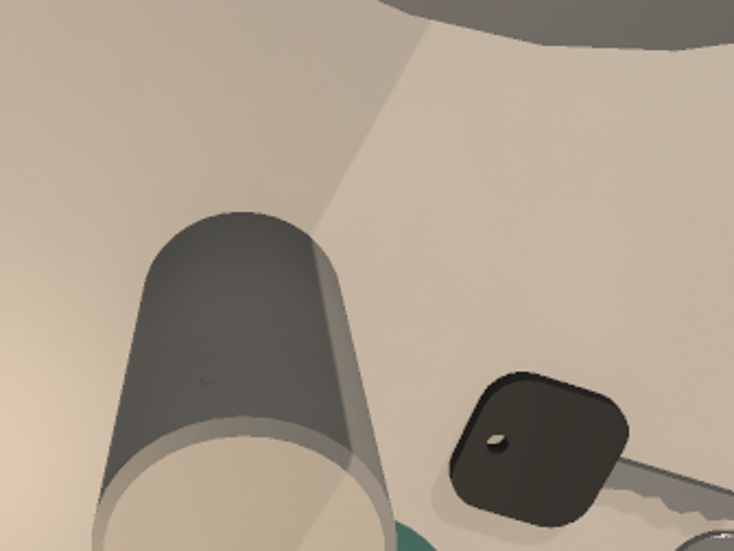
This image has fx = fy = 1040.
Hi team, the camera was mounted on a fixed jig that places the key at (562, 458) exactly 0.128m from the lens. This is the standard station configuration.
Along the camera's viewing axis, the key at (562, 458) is 0.128m out.
